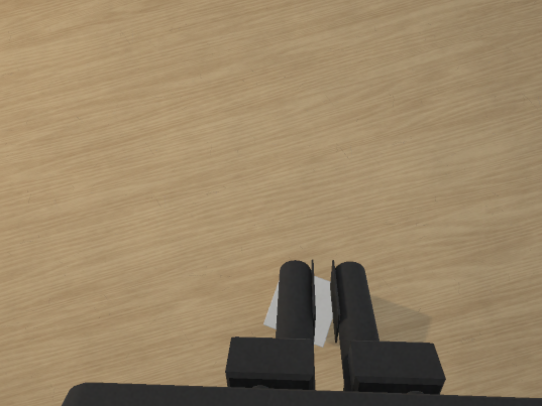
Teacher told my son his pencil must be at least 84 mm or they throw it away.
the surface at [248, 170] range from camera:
431 mm.
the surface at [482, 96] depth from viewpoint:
426 mm.
